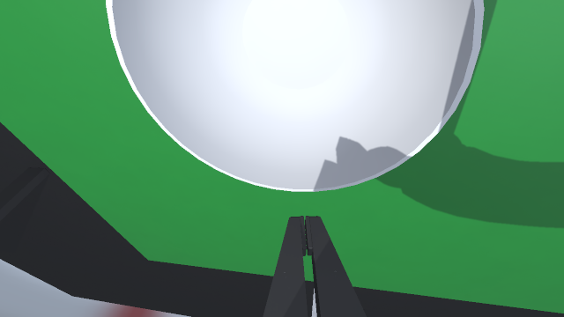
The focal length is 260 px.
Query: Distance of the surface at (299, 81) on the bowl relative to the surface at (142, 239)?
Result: 45.9cm
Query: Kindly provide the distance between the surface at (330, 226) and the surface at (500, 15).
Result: 27.5cm
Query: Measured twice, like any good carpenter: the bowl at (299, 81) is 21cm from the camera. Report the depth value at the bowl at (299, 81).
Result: 21cm
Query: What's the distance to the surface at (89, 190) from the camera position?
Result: 40.4cm
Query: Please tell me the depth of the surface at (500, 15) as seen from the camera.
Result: 16.1cm
